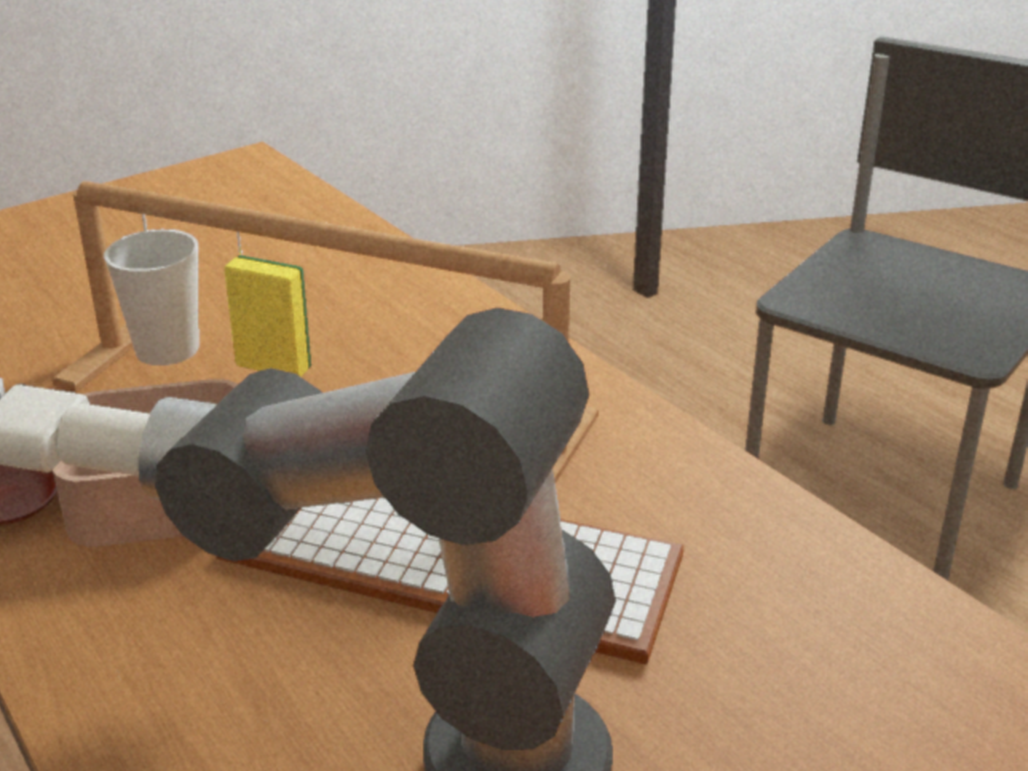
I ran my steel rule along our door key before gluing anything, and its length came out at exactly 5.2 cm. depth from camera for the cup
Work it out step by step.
True size ≈ 13.2 cm
Endpoints: (150, 230), (150, 364)
Apparent size = 364 - 230 = 134 px
Focal length ≈ 1270 px
Depth = focal length × true size / apparent size = 1270 × 13.2 / 134 = 125.1 cm
